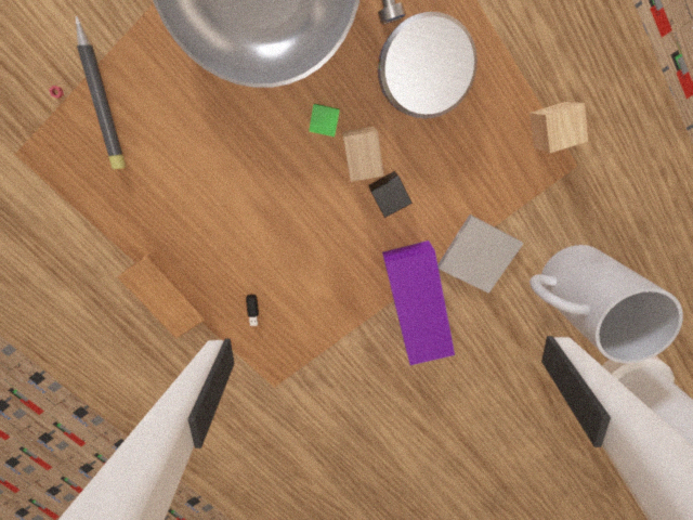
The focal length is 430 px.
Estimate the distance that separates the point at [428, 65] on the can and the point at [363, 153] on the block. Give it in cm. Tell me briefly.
It's about 9 cm.
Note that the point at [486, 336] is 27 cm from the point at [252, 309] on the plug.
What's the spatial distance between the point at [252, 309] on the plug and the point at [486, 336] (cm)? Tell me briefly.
Straight line: 27 cm.
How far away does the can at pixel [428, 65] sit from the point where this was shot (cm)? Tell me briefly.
36 cm.
